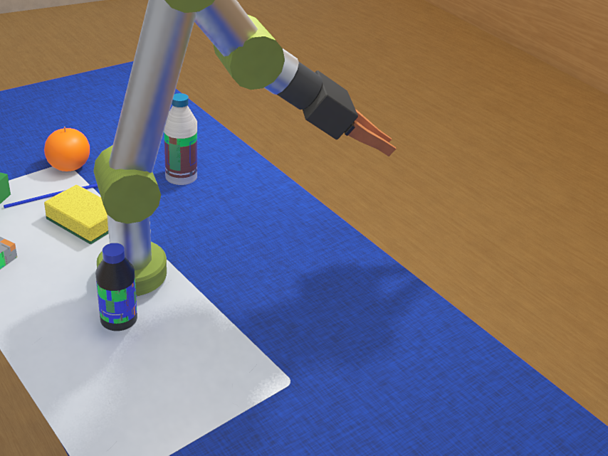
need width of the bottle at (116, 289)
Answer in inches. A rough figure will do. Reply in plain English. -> Around 2 inches, I'd say.
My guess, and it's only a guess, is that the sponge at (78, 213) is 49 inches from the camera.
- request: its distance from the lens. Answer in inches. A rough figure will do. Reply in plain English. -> Around 50 inches.
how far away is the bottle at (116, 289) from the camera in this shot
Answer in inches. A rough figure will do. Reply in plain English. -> Roughly 41 inches.
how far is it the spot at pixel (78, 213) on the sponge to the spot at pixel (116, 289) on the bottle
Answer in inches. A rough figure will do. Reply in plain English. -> Looks like 10 inches.
